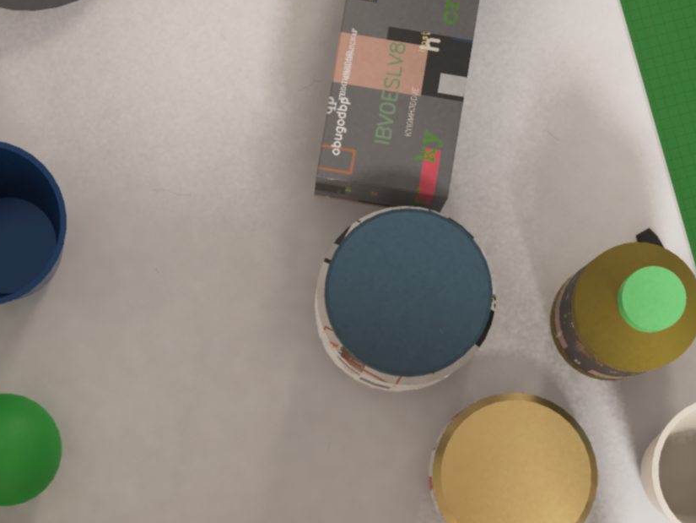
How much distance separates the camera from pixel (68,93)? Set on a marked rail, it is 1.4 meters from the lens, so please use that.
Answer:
1.4 meters
